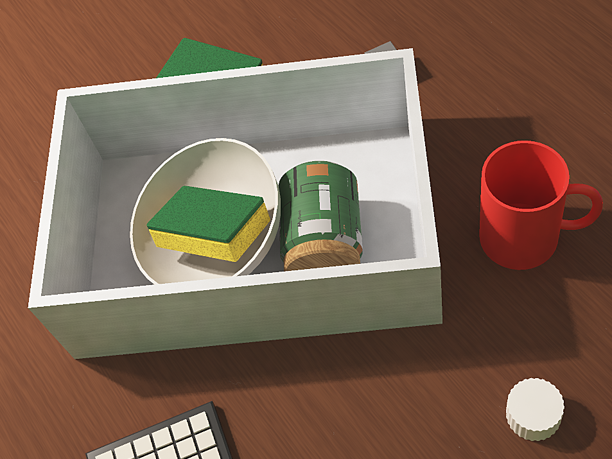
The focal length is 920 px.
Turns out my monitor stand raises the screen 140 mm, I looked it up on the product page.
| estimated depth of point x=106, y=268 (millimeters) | 1004 |
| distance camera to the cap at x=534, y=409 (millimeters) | 829 |
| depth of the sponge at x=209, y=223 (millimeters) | 926 |
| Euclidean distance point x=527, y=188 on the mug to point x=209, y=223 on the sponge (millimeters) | 329 |
